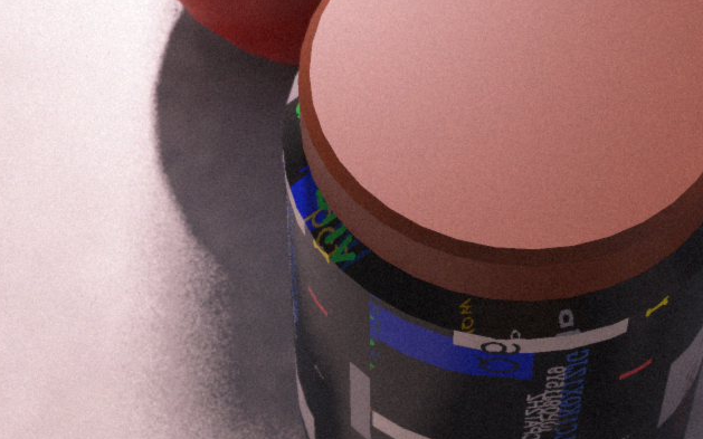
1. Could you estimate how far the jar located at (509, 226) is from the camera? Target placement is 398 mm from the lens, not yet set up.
373 mm
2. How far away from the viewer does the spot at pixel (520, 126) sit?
384 mm
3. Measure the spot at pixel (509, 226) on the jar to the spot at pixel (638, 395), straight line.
59 mm
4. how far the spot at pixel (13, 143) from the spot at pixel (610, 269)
191 mm
